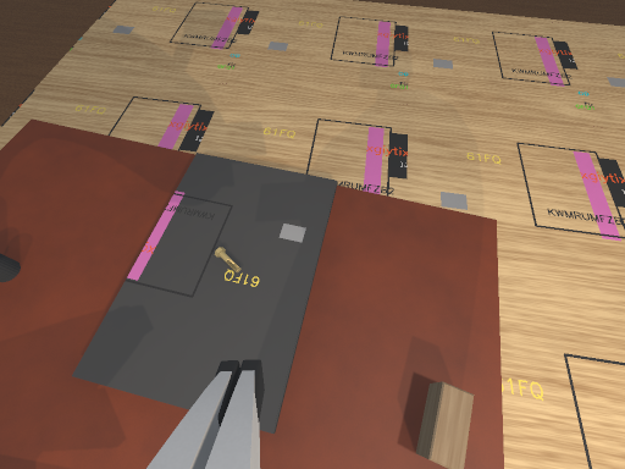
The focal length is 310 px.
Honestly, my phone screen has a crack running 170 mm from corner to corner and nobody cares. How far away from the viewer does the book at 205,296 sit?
Close to 246 mm.

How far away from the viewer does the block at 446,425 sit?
194 mm, roughly.

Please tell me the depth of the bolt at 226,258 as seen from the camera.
255 mm from the camera.

